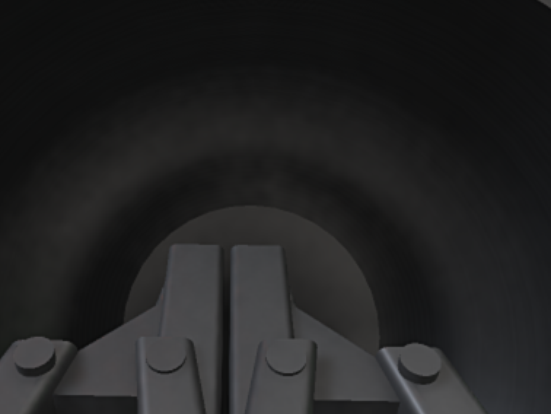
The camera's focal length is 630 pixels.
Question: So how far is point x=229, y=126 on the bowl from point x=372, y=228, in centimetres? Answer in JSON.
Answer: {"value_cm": 3.9}

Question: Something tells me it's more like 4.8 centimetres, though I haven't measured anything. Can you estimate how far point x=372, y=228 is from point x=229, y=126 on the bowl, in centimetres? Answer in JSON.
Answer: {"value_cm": 3.9}

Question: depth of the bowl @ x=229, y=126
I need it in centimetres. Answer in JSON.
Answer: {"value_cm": 13.6}

